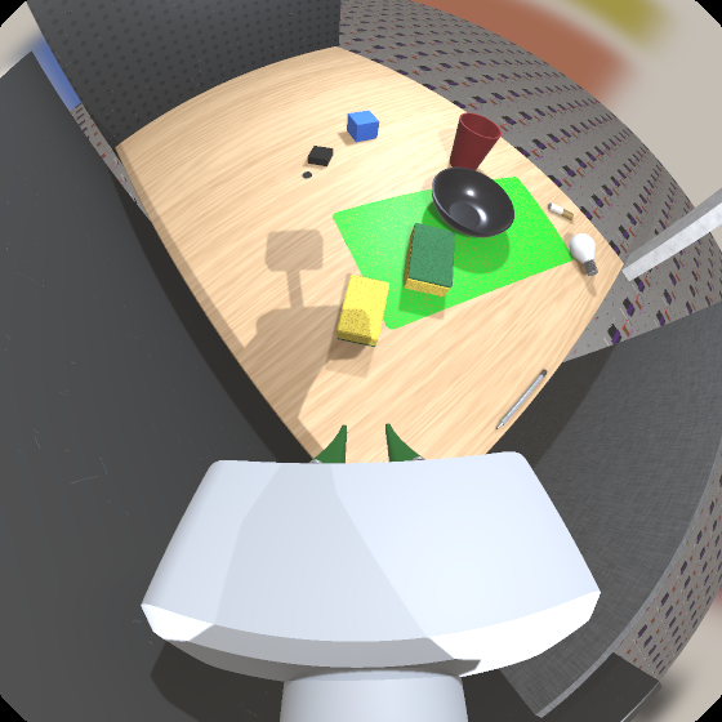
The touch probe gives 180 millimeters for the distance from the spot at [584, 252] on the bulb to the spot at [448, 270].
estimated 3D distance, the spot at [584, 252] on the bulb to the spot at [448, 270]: 180 millimeters
